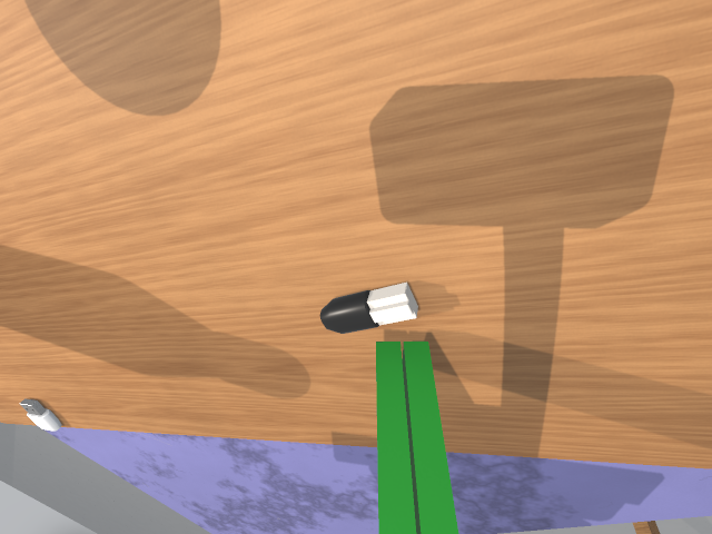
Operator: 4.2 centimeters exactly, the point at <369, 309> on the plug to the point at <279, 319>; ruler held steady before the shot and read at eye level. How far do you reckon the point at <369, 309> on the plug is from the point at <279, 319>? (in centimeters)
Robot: 4.2 centimeters
